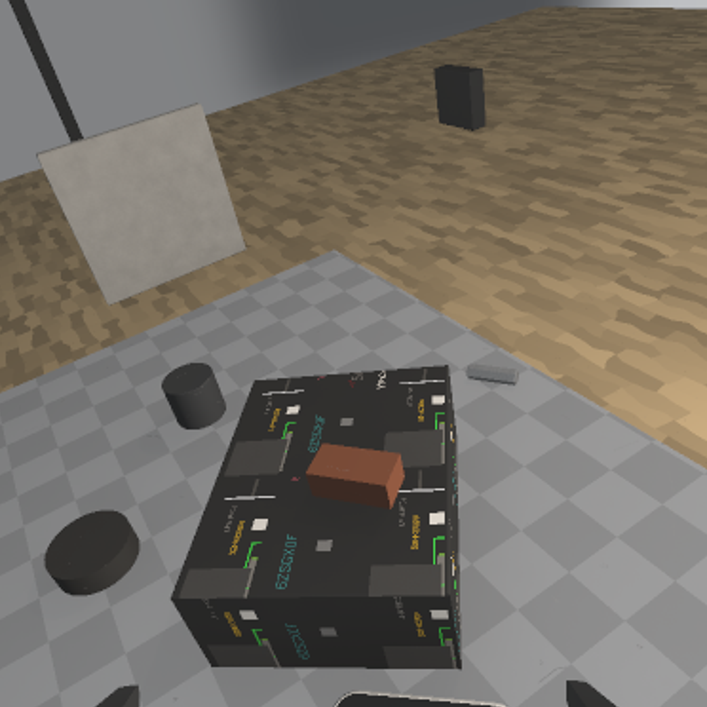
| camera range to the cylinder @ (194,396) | 39 centimetres |
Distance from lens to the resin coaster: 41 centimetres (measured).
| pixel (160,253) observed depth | 235.5 centimetres |
